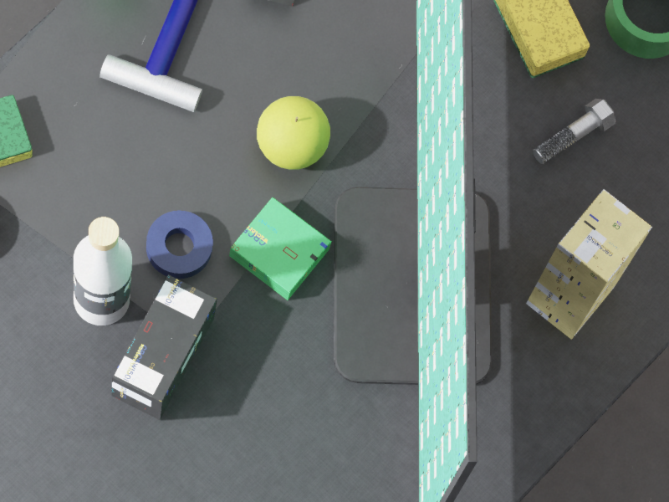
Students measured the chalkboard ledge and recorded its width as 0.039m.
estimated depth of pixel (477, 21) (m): 3.08
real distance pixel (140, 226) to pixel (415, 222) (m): 0.3
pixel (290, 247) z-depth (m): 2.95
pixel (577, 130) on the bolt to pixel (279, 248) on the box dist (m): 0.36
